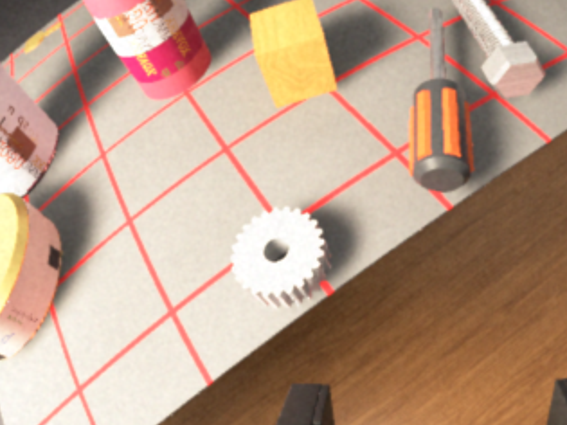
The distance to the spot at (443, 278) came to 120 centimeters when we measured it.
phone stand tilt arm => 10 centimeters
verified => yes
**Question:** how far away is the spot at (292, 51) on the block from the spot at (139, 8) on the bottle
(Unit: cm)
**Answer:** 10.5 cm

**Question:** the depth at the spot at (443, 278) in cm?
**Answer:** 120 cm

